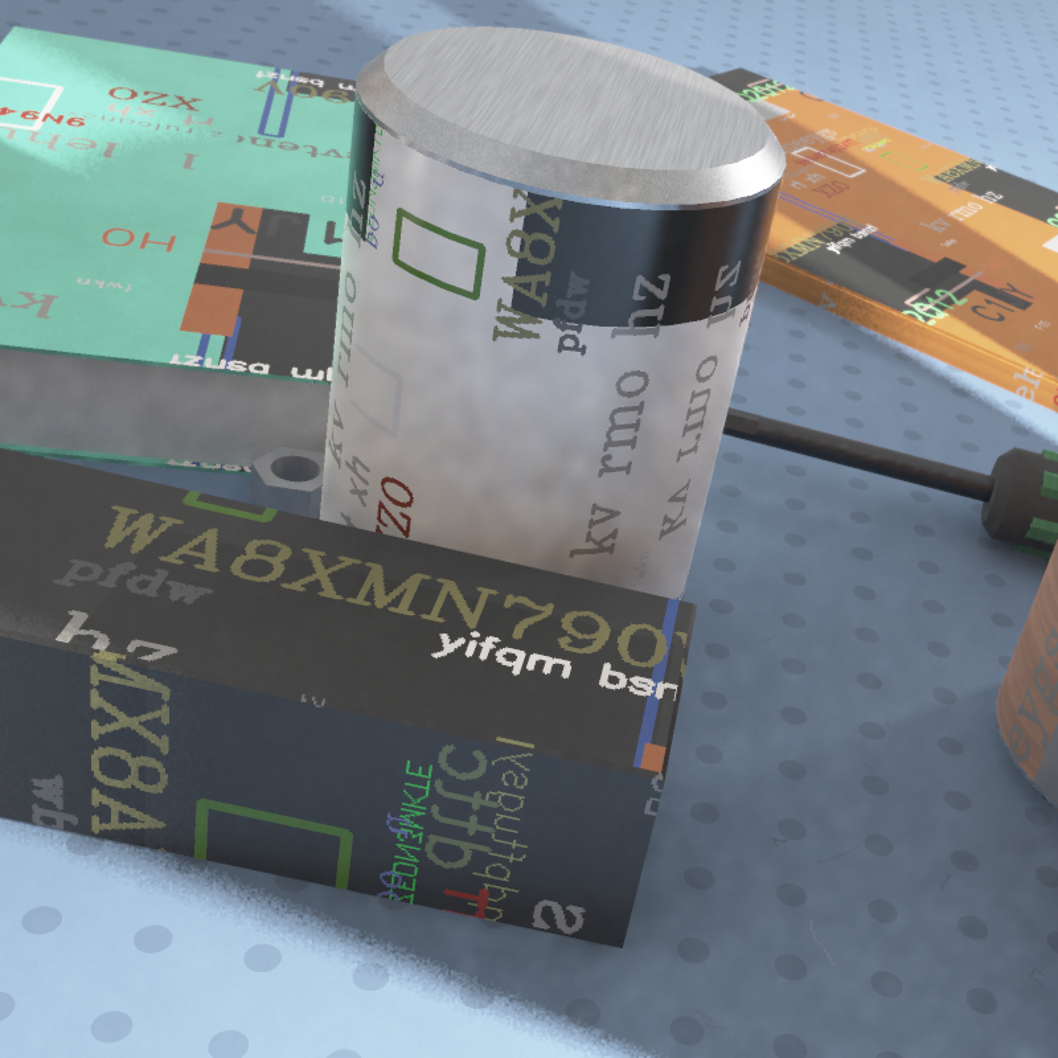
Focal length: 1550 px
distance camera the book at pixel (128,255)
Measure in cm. Roughly 36 centimeters from the viewpoint.
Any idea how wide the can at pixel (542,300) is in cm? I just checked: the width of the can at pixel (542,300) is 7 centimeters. Using the given value, 7 centimeters.
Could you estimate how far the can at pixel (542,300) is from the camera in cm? 24.6 centimeters.
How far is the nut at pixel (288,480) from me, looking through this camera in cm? 34.1 centimeters.
